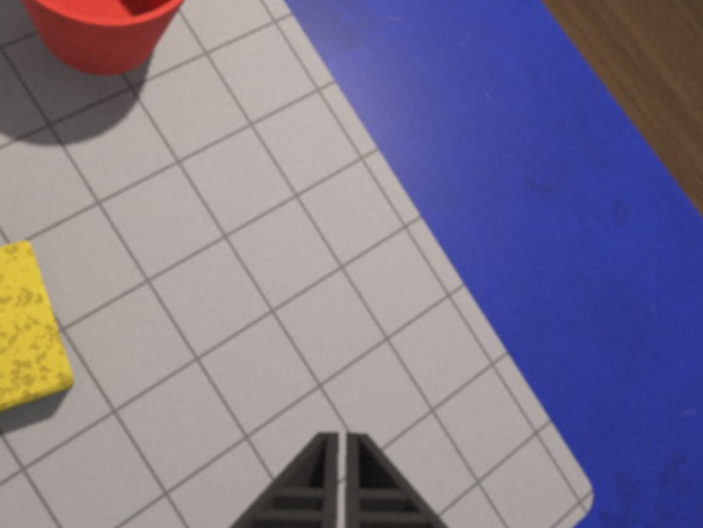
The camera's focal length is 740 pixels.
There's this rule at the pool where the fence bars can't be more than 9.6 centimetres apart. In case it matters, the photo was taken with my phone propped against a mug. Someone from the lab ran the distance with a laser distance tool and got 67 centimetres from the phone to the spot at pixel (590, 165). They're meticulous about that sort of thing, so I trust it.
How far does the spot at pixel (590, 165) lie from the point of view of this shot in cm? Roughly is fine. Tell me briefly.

67 centimetres.

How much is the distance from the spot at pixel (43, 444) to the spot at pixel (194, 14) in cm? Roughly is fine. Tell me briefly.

Straight line: 33 centimetres.

